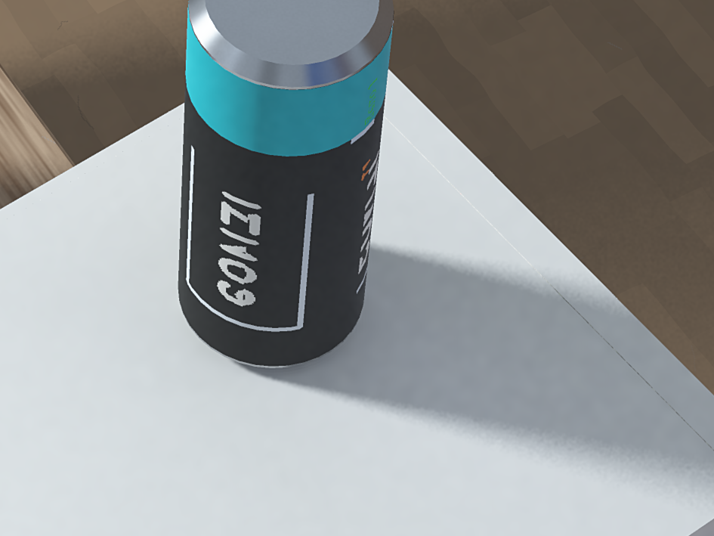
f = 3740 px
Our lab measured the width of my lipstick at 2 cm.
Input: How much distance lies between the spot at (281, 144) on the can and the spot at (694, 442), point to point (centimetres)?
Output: 16.2 cm
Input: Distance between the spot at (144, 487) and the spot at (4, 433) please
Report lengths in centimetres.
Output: 4.3 cm
